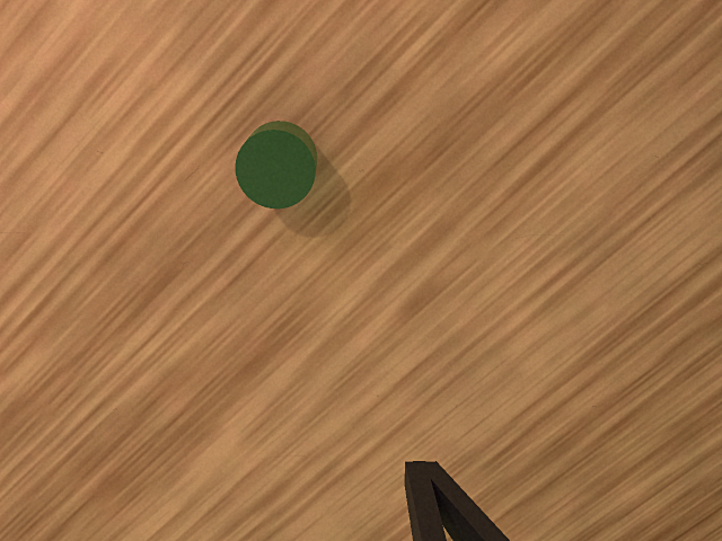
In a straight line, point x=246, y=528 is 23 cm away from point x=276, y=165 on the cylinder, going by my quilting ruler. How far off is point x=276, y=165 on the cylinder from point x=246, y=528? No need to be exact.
No need to estimate: it's 23 cm.
